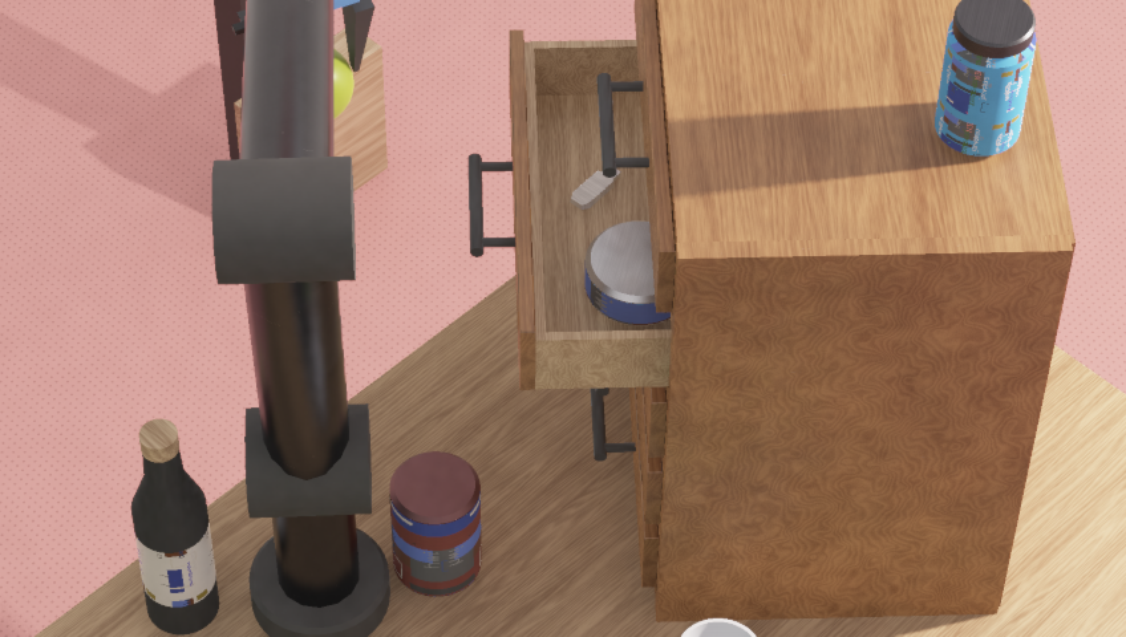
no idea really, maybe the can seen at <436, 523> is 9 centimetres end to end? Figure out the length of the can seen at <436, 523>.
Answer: 13 centimetres
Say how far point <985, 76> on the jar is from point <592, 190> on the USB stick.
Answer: 39 centimetres
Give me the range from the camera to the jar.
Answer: 220 centimetres
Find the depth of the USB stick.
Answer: 247 centimetres
